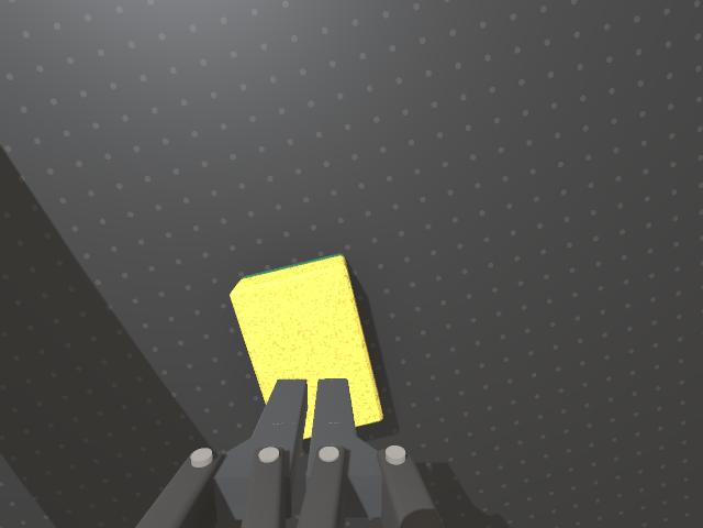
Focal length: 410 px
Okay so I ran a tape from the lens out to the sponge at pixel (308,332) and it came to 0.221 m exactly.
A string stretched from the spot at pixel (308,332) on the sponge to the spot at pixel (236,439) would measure 0.106 m.
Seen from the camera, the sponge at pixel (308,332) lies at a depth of 0.221 m.
